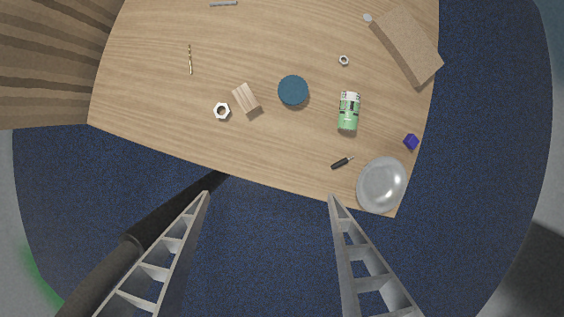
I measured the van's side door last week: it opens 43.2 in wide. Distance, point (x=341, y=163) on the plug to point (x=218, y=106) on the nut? 9 in
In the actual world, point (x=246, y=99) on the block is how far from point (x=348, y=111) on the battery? 6.4 in
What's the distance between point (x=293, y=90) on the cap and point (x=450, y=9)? 85.7 in
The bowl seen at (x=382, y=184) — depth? 13.9 in
